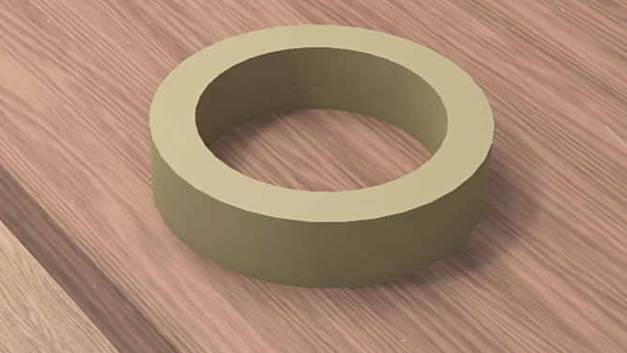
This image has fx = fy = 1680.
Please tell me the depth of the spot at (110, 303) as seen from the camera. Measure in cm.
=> about 48.8 cm
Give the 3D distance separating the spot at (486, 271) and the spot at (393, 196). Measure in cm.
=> about 3.7 cm
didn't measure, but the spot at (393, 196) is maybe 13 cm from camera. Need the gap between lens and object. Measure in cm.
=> about 47.3 cm
